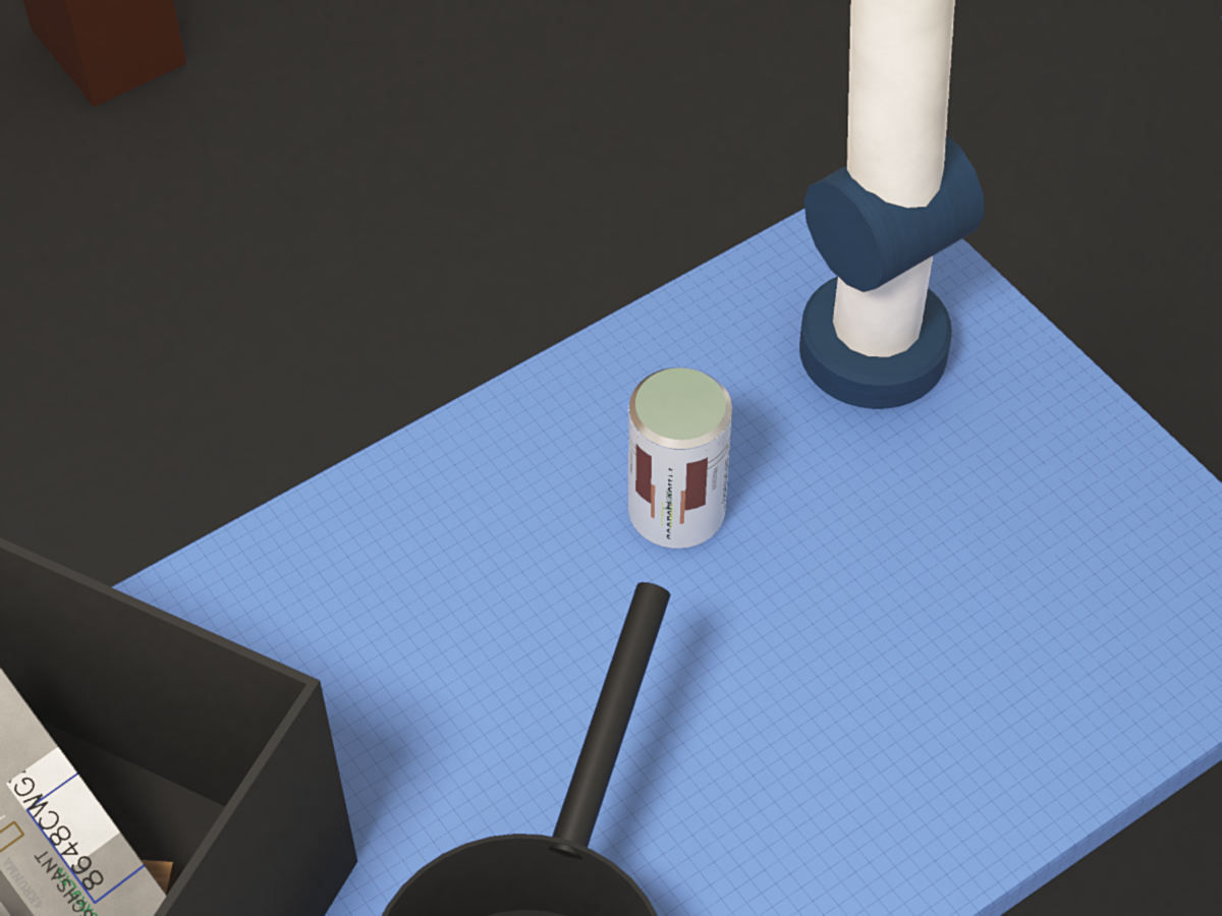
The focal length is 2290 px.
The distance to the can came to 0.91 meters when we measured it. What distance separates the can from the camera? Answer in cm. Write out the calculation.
Distance ≈ 91.0 cm (given)
So the depth is 91.0 cm.
